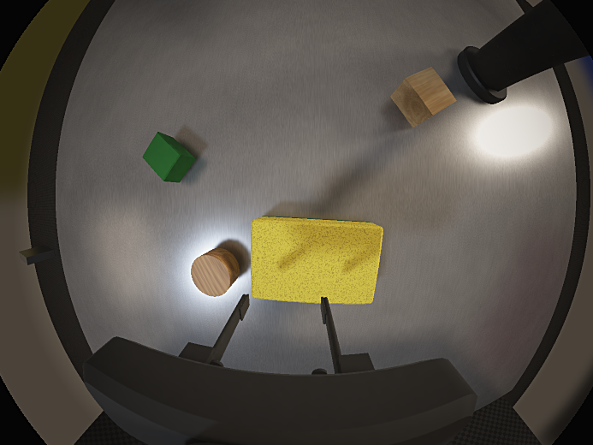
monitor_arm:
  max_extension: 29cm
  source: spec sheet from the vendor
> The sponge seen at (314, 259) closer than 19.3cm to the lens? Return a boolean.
True
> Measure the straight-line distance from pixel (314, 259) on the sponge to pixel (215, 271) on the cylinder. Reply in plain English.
The straight-line distance between pixel (314, 259) on the sponge and pixel (215, 271) on the cylinder is 9.4cm.
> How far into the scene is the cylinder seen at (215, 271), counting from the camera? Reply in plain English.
Along the camera's viewing axis, the cylinder seen at (215, 271) is 18.3cm out.
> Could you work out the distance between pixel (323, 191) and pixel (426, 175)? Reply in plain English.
Going straight from pixel (323, 191) to pixel (426, 175) covers 11.4cm.
